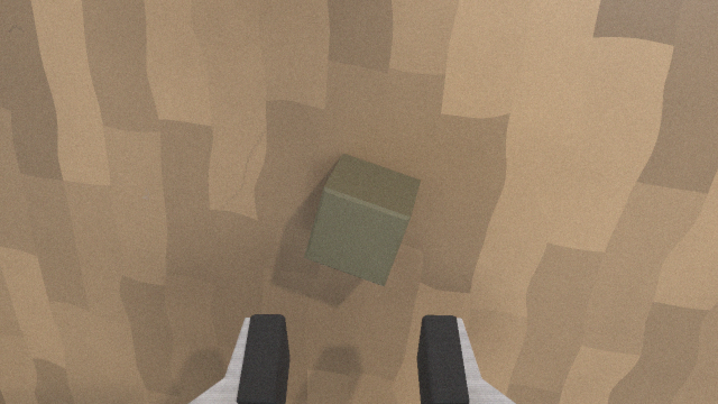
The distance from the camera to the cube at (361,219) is 14 cm.
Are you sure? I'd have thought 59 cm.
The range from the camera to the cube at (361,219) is 14 cm.
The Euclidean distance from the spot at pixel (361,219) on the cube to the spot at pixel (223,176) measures 5 cm.
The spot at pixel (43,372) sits 22 cm from the camera.
